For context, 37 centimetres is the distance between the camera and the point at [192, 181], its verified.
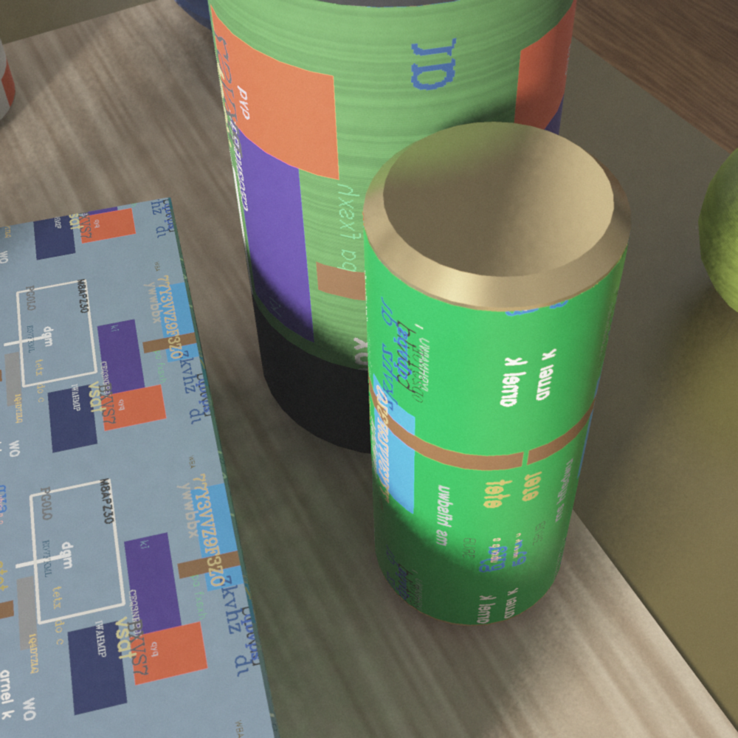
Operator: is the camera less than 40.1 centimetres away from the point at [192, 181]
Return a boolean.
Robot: true
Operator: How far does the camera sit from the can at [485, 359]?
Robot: approx. 19.1 centimetres
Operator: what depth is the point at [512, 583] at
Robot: approx. 25.1 centimetres
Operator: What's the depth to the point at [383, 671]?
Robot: approx. 26.1 centimetres
